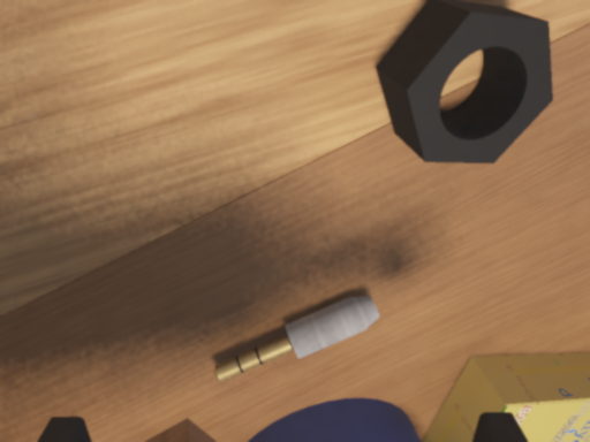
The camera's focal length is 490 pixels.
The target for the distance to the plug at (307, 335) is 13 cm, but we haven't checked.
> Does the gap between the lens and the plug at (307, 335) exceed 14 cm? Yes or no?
yes
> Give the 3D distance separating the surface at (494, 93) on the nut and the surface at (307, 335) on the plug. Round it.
roughly 10 cm
